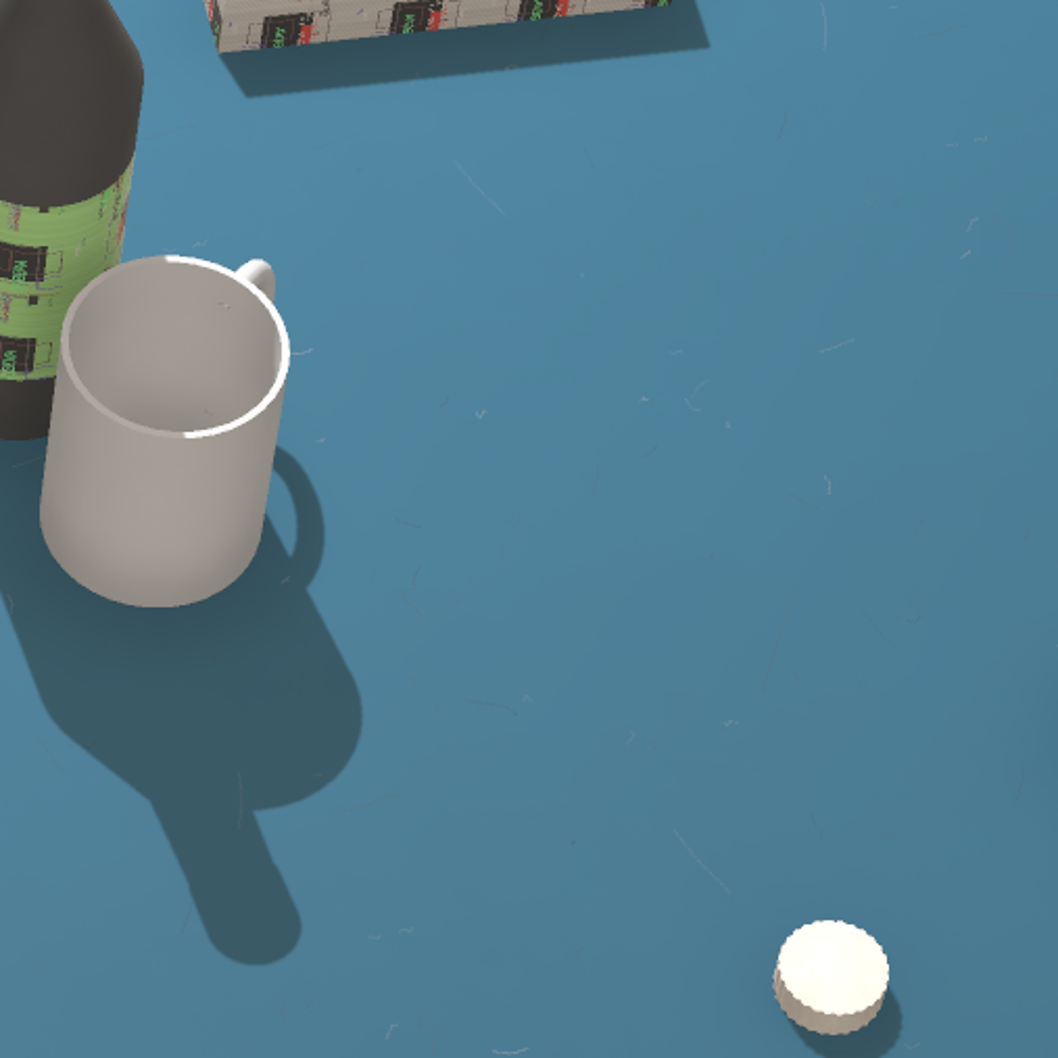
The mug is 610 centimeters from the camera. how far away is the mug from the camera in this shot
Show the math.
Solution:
Distance from the camera = 610.0 cm (given)
There's nothing to calculate: the depth is 610.0 cm.
